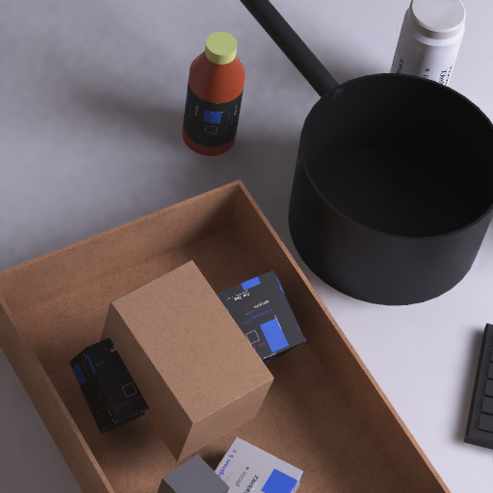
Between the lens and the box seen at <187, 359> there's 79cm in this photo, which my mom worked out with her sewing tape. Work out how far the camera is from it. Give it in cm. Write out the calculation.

Distance from the camera ~ 79.0 cm, as given
No estimate is needed, so the answer is 79.0 cm.
